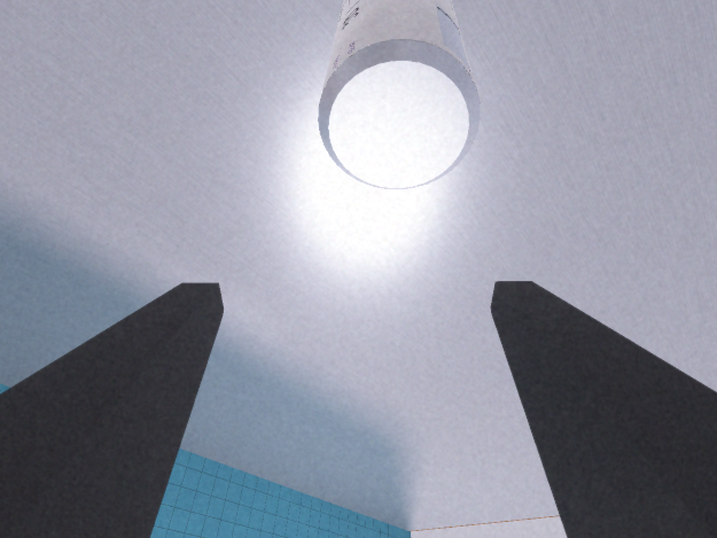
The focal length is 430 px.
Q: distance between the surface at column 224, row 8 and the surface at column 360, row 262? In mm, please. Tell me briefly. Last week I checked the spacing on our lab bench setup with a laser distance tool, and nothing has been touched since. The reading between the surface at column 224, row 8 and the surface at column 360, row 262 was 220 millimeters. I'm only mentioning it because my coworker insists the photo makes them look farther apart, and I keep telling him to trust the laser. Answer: 220 millimeters
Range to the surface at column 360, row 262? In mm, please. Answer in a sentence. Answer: That's 391 millimeters.
